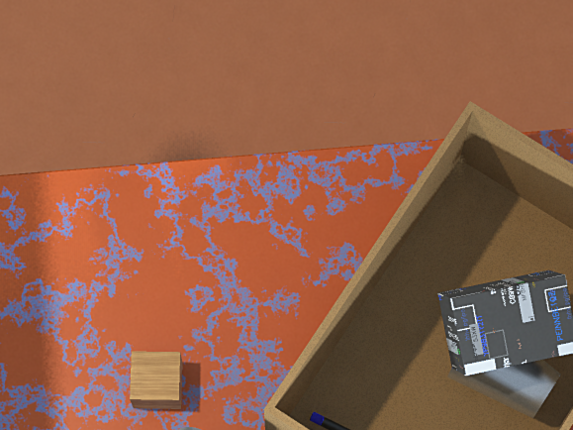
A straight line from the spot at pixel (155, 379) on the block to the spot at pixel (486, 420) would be 35 centimetres long.
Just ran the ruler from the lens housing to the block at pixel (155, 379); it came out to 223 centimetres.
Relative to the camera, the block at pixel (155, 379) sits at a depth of 223 centimetres.
